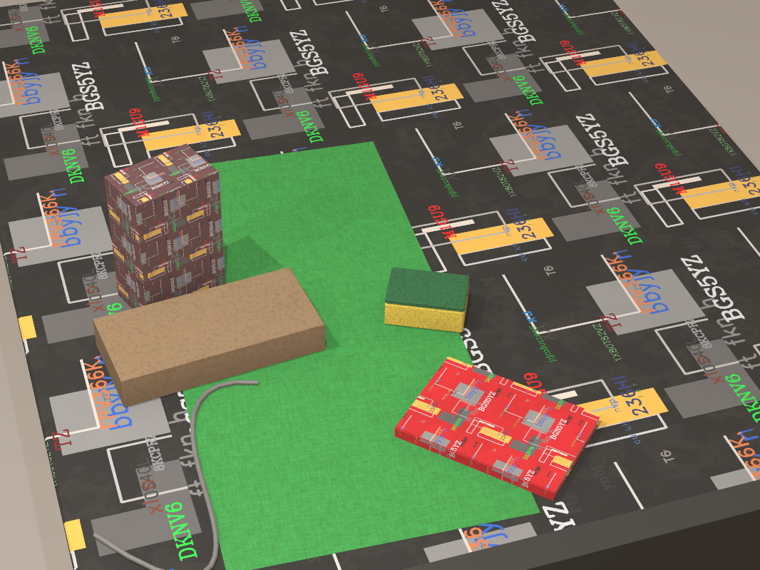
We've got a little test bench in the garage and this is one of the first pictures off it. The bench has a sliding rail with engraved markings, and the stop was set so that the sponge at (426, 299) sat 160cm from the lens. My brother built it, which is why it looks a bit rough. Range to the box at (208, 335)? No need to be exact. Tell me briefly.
It's 155cm away.
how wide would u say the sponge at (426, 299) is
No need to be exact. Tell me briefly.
8cm
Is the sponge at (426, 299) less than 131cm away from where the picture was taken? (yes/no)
no
